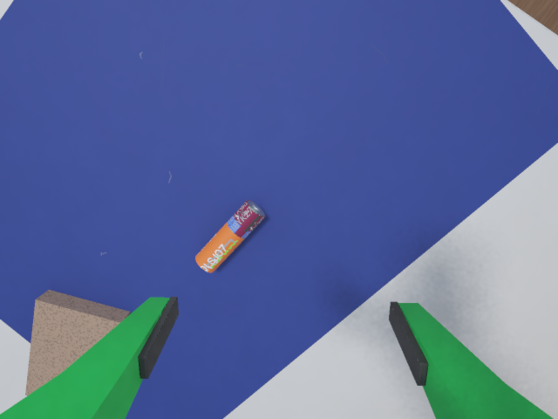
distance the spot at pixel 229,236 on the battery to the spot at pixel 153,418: 9 in
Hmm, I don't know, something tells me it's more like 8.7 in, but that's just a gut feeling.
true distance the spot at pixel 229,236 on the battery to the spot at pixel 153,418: 9 in
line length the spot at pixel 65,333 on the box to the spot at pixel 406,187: 13.2 in
